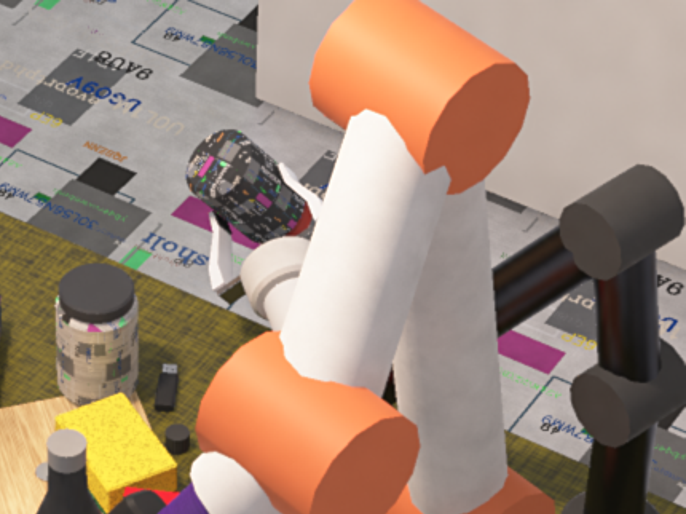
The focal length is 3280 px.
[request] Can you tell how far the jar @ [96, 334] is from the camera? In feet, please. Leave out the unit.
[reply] 9
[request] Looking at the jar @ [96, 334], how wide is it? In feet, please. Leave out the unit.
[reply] 0.2
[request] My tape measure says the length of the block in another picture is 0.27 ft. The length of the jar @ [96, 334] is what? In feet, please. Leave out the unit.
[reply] 0.4
